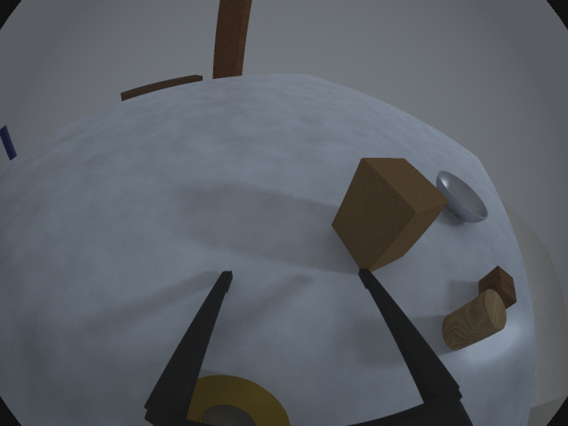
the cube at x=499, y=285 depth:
13.2 centimetres.
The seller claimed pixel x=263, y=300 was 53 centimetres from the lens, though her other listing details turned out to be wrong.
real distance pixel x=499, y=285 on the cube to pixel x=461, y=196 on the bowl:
22.4 centimetres.
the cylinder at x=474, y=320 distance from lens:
10.1 centimetres.
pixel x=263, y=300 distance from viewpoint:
14.2 centimetres.
